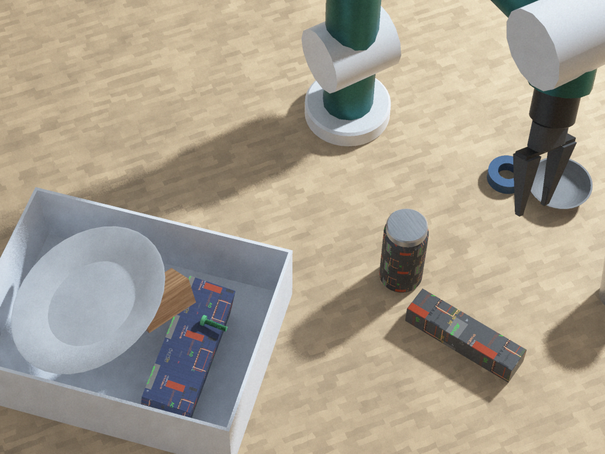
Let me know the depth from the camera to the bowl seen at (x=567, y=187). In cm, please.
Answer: About 216 cm.
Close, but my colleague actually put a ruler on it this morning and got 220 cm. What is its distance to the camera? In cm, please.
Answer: That's given as 220 cm.
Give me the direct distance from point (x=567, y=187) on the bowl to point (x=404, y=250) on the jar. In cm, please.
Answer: Straight line: 37 cm.
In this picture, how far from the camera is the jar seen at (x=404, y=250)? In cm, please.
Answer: The depth is 198 cm.
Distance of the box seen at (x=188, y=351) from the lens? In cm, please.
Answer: That's 193 cm.
